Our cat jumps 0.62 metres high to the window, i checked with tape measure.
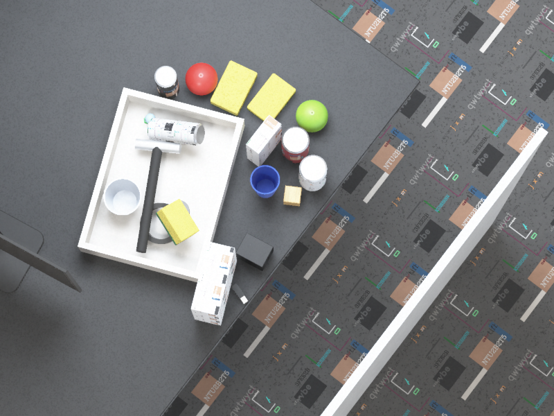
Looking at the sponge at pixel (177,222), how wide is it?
0.07 metres

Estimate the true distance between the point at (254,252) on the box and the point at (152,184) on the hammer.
0.3 metres

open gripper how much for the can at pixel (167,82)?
0.05 metres

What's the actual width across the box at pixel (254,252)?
0.07 metres

